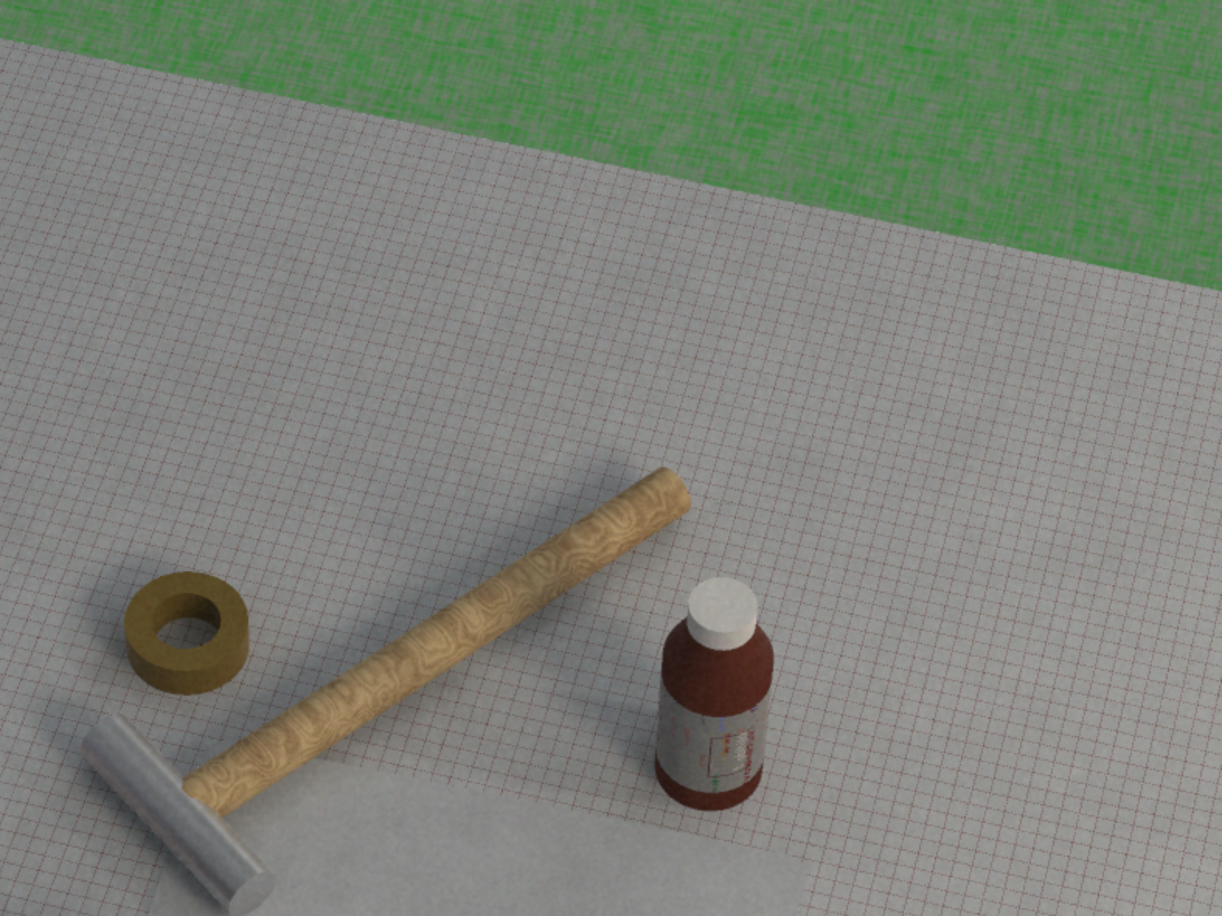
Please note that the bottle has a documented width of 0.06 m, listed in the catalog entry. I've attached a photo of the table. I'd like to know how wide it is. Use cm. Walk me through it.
Physical span = 6.0 cm (your figure)
So the width is 6.0 cm.
